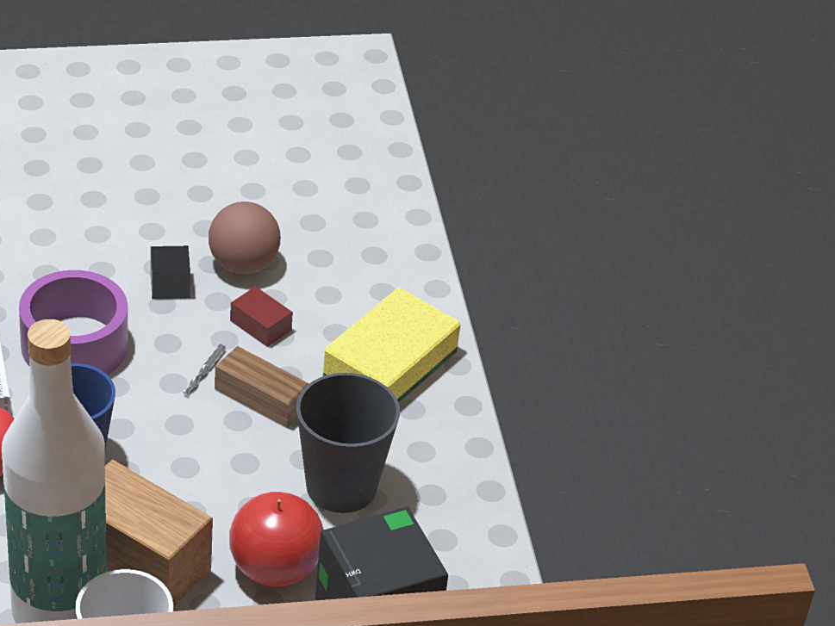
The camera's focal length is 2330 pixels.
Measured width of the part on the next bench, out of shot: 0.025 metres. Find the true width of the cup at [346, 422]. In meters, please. I'd say 0.07 metres.
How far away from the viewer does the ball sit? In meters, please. Roughly 2.11 metres.
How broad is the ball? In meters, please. The ball: about 0.07 metres.
